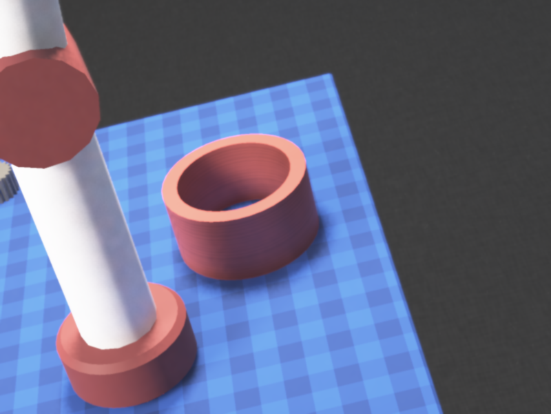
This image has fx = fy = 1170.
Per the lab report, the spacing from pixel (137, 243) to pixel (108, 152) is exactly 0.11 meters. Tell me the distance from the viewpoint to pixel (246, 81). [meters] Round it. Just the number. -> 2.17
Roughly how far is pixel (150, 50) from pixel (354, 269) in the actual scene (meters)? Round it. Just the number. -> 1.78
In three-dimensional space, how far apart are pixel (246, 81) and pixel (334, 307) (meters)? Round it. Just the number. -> 1.59
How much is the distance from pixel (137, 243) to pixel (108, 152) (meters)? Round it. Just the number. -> 0.11
